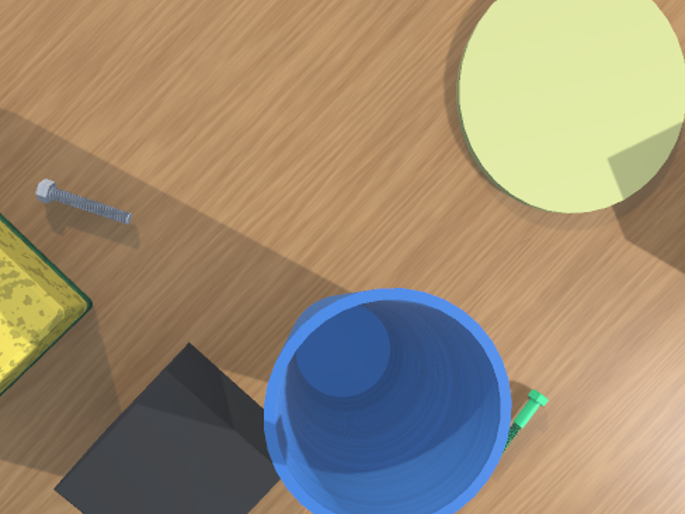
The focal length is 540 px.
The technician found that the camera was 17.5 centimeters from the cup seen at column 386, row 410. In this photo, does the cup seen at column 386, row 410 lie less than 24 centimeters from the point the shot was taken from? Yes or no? yes
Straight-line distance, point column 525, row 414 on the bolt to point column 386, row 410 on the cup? 6.2 centimeters
